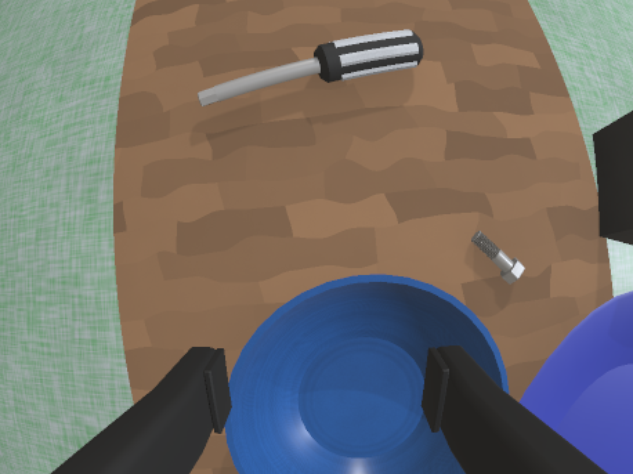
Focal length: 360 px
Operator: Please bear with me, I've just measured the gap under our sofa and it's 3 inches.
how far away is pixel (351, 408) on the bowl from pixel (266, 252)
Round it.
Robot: around 4 inches
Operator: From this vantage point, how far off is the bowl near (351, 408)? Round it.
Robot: around 7 inches
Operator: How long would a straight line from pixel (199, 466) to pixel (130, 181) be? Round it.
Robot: around 7 inches
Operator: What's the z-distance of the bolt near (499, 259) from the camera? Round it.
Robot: around 7 inches
